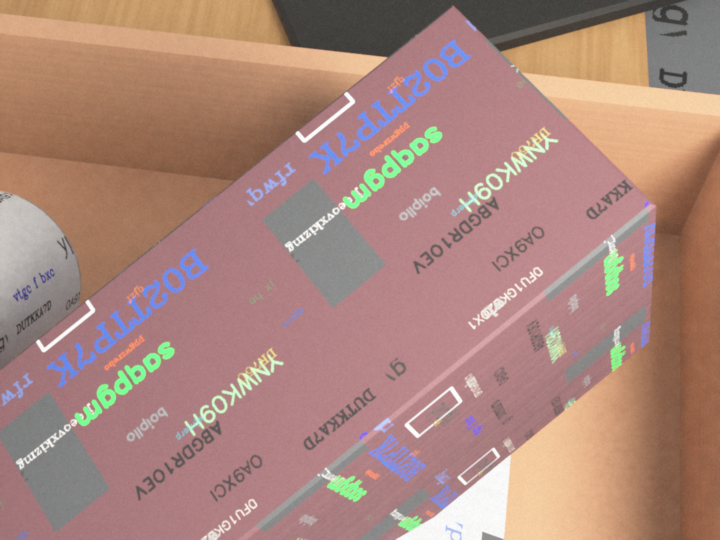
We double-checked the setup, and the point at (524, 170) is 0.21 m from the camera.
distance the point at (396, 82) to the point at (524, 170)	0.033 m
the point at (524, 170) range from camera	0.21 m
